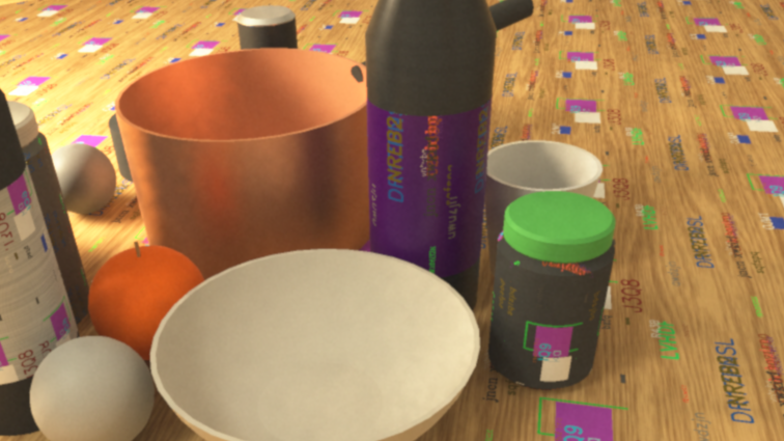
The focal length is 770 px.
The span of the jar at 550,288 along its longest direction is 4.6 in.
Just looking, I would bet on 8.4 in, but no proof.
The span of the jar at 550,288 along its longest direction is 4.6 in.
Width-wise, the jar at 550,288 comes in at 2.5 in.
